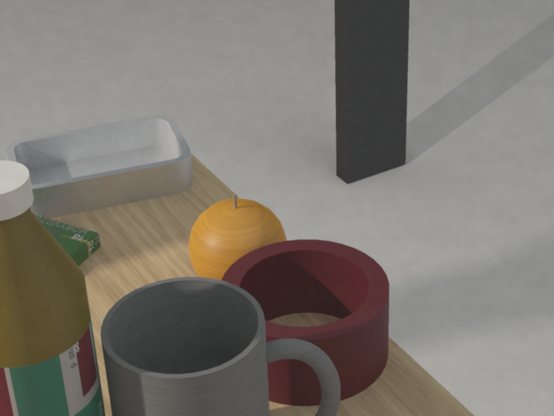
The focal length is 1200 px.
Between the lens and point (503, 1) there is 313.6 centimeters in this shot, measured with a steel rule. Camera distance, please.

313.6 centimeters.

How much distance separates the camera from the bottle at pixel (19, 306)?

51.7 centimeters.

